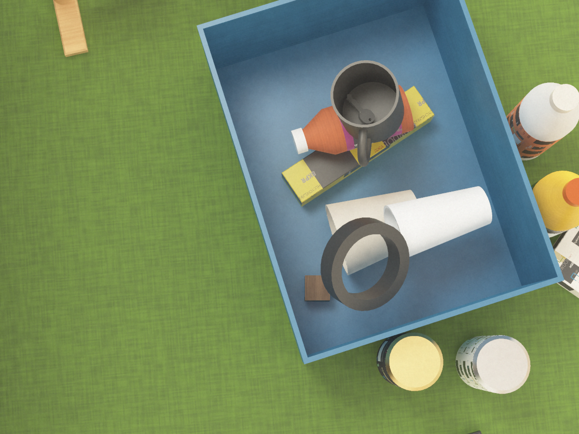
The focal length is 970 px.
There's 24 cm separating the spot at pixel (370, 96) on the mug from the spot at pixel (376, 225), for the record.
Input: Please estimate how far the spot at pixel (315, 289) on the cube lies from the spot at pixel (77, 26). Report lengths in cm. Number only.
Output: 61.9
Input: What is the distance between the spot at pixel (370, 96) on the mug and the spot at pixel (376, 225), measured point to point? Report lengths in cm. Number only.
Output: 24
